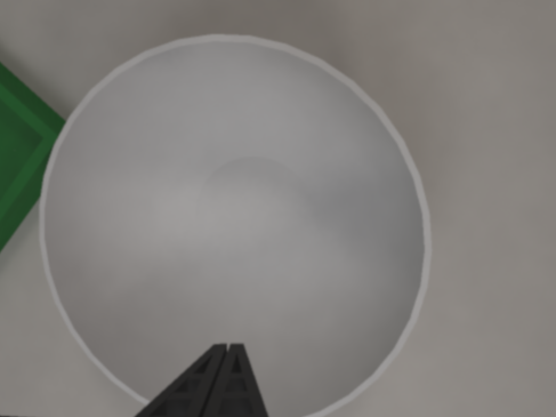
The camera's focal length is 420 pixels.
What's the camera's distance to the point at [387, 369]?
Somewhere near 26.6cm.
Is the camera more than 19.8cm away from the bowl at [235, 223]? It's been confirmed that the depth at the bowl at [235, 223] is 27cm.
Yes.
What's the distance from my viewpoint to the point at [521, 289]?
That's 24.8cm.
